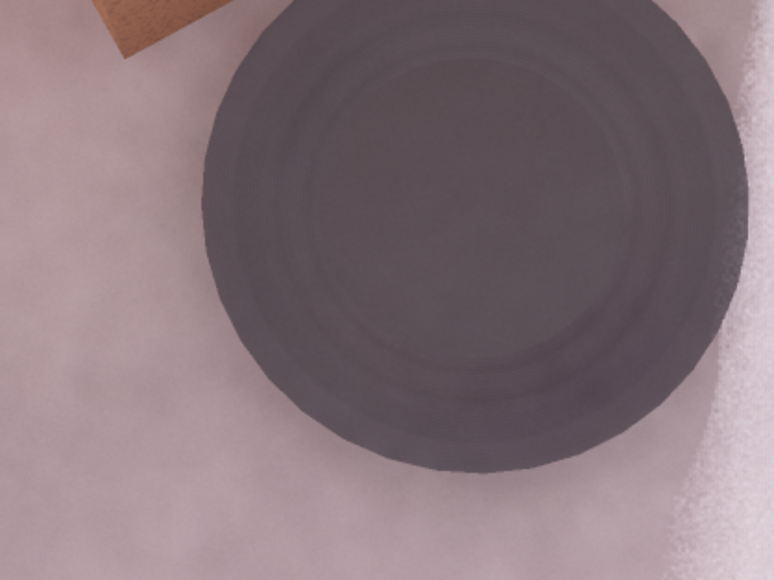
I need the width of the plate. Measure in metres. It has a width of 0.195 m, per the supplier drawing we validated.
0.195
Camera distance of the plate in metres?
0.785
